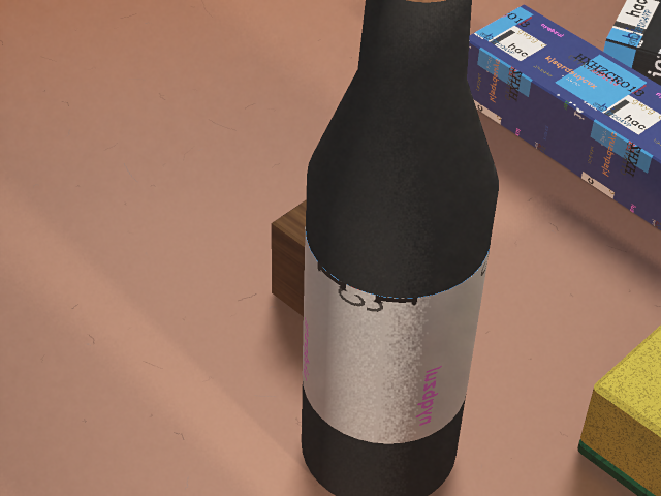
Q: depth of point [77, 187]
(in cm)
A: 61.2 centimeters
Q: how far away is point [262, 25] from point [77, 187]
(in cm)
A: 15.1 centimeters
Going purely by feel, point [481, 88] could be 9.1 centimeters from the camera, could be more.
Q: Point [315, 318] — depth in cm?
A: 44.3 centimeters
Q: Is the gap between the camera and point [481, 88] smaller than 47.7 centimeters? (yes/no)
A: no
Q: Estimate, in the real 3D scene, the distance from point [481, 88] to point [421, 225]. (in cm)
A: 26.7 centimeters
